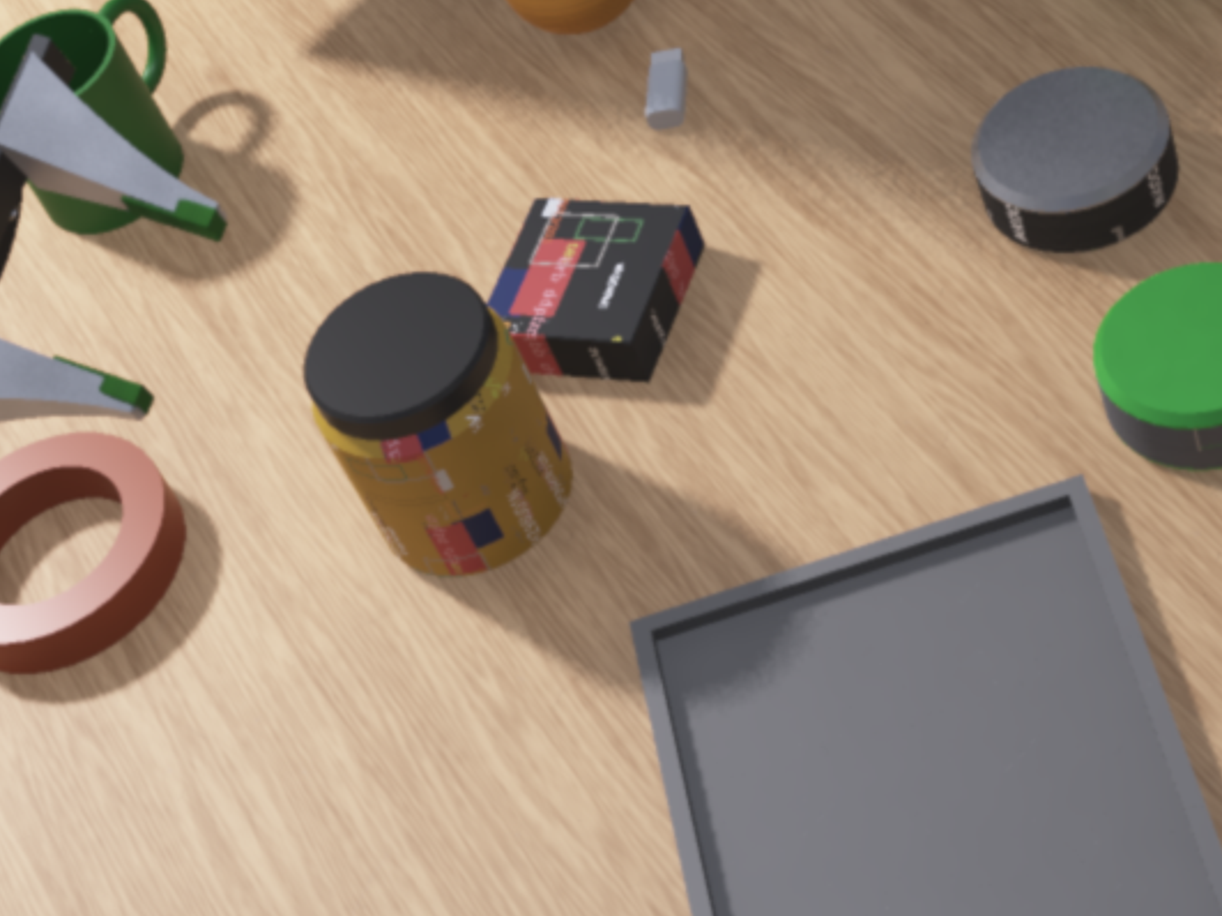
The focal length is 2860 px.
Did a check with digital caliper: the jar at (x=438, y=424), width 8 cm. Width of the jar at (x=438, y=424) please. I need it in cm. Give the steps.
True size ≈ 8.0 cm, as given
There's nothing to calculate: the width is 8.0 cm.
